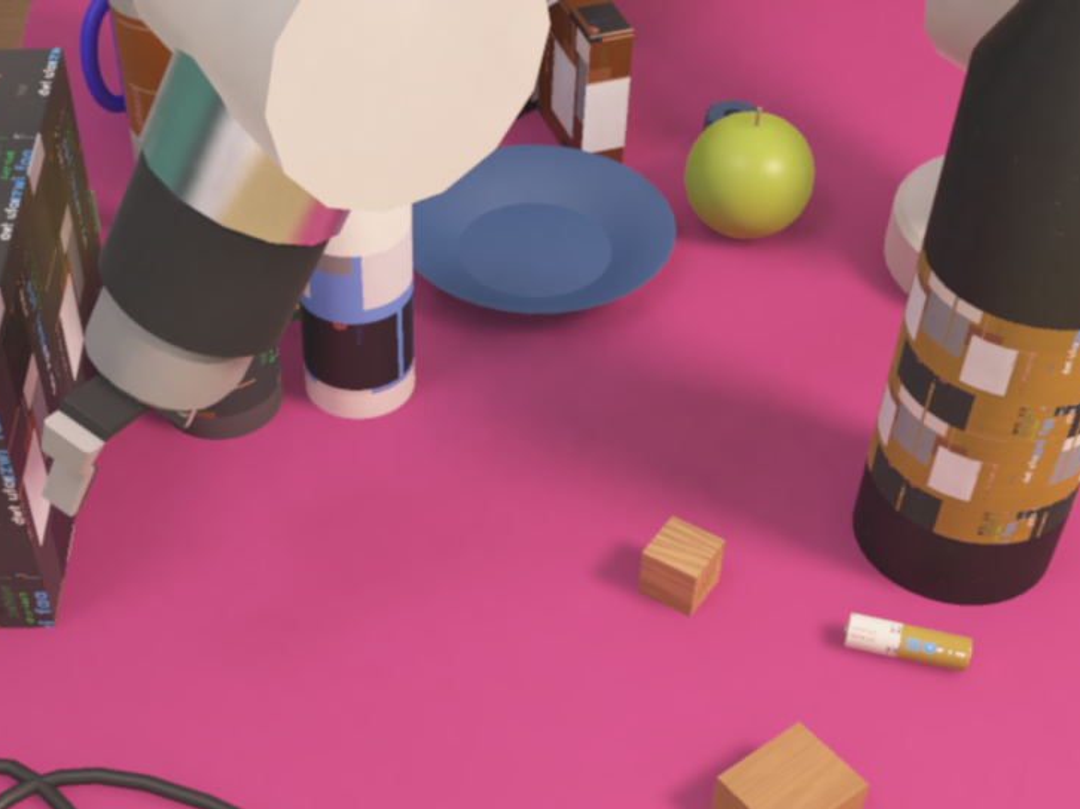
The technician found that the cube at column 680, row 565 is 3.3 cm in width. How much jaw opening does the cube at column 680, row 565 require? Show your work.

Physical span ≈ 3.3 cm (from the question)
So the width is 3.3 cm.
